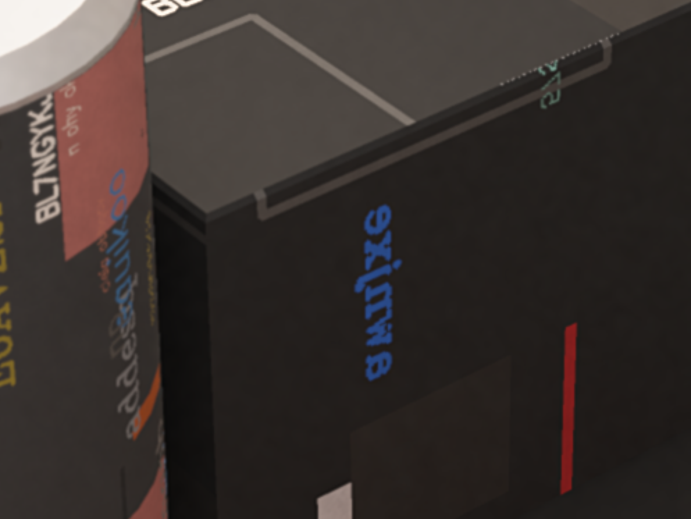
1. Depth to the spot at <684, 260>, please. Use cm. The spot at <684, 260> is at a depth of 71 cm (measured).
71
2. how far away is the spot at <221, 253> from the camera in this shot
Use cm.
62.4
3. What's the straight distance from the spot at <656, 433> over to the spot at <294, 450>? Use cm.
10.3
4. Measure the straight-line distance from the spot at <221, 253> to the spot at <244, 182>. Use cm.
1.3
